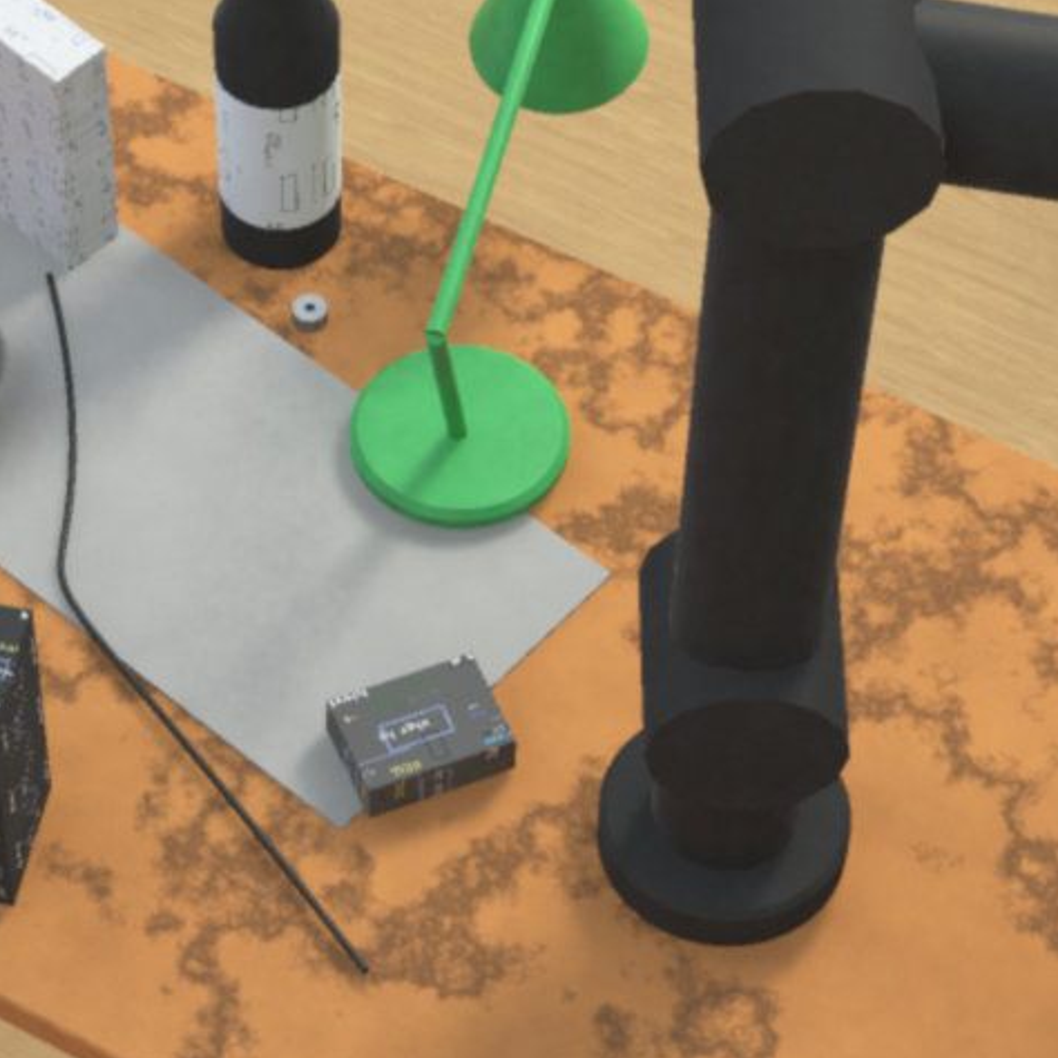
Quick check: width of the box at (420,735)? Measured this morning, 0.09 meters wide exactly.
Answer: 0.09 meters
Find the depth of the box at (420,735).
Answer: approximately 2.31 meters
